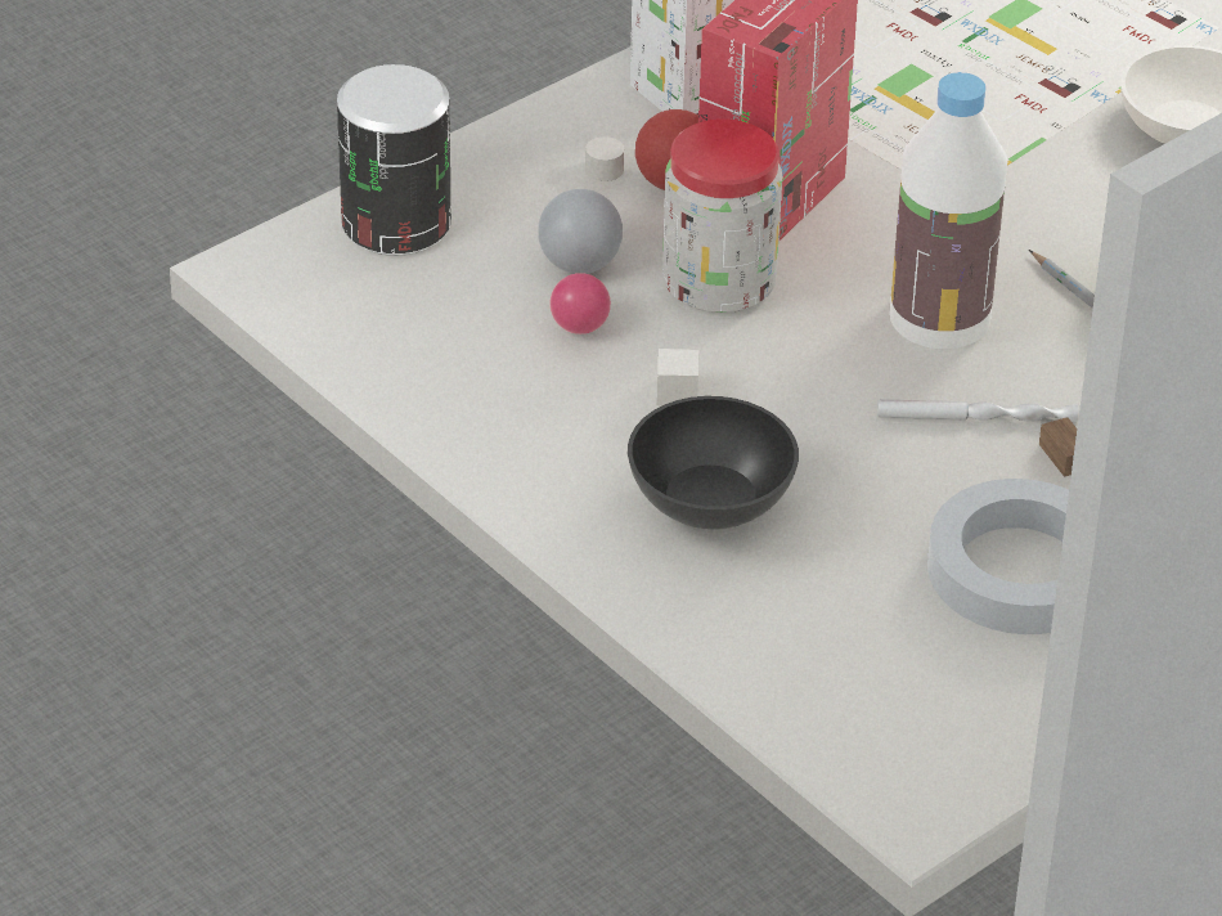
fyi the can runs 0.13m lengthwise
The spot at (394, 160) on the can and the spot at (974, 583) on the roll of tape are 0.51m apart.
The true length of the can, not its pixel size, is 0.13m.
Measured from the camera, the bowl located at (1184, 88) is 2.74m away.
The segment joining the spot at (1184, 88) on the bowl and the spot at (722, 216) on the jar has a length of 0.44m.
